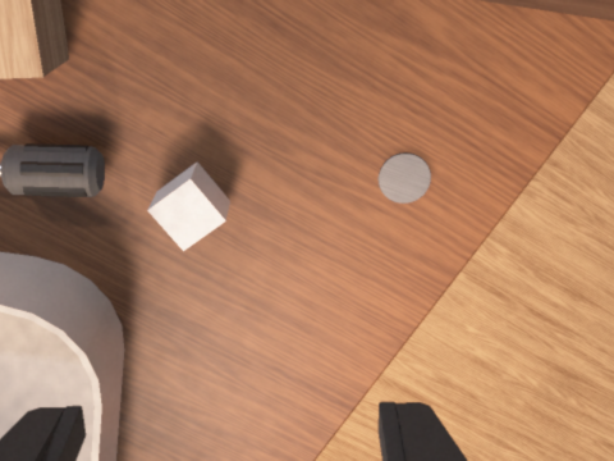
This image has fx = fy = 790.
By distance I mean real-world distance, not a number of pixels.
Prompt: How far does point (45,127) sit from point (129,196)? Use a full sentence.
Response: A straight line from point (129,196) to point (45,127) would be 51 mm long.

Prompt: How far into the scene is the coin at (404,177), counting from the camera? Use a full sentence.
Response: The distance from the camera to the coin at (404,177) is 388 mm.

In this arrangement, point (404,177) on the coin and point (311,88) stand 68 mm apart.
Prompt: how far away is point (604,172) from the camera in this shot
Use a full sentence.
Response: The scene depth at point (604,172) is 1377 mm.

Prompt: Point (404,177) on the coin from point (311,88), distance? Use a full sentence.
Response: The Euclidean distance from point (404,177) on the coin to point (311,88) measures 68 mm.

